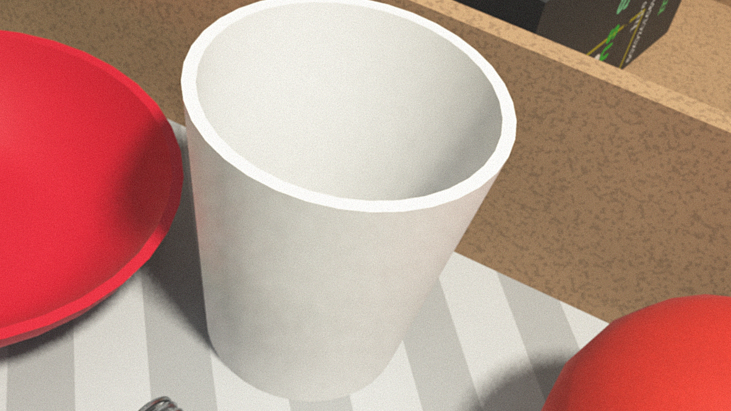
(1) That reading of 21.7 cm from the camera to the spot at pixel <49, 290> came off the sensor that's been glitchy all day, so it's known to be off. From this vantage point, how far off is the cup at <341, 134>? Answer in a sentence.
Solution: Along the camera's viewing axis, the cup at <341, 134> is 28.1 cm out.
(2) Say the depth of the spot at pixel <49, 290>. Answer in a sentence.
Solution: The camera depth at the spot at pixel <49, 290> is 27.7 cm.
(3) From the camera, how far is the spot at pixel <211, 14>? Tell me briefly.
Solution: The spot at pixel <211, 14> sits 30.6 cm from the camera.
